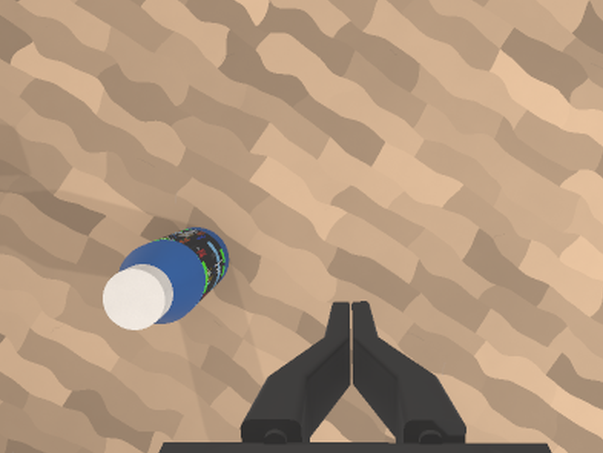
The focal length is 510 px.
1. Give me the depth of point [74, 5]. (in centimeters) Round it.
about 35 cm
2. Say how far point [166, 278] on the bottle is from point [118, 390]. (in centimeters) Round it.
about 17 cm
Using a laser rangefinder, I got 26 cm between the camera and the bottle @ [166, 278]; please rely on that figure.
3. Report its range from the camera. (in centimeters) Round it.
26 cm
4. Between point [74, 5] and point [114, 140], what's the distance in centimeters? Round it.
about 10 cm
